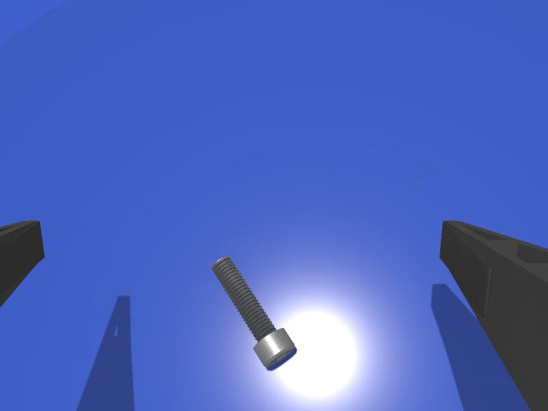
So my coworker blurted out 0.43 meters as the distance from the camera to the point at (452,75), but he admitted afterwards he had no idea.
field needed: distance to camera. 0.212 meters
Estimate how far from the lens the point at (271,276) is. 0.19 meters
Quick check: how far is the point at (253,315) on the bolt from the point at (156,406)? 0.046 meters
